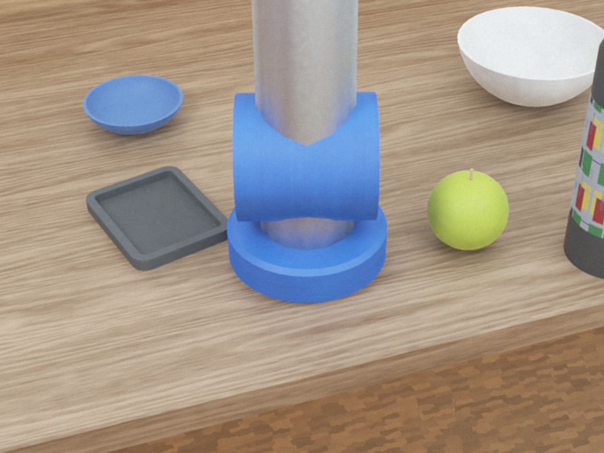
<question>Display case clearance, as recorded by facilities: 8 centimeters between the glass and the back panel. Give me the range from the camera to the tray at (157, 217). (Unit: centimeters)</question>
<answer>Roughly 92.7 centimeters from the viewpoint.</answer>
